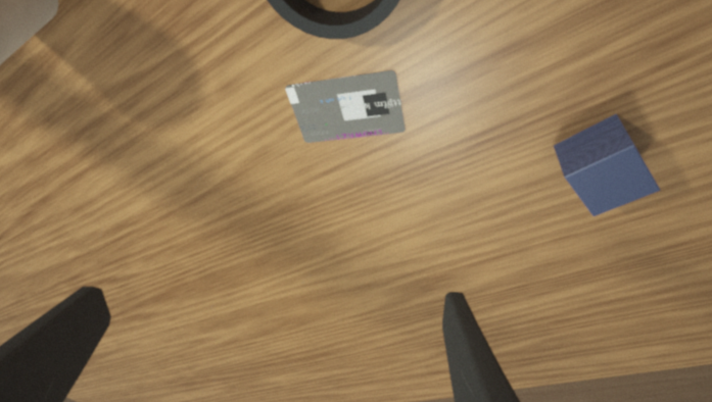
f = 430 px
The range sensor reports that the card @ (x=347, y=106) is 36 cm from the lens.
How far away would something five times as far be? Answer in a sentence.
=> Going by the figure you gave, it's 180 cm.
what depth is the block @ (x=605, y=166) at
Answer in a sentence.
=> It's 32 cm away.
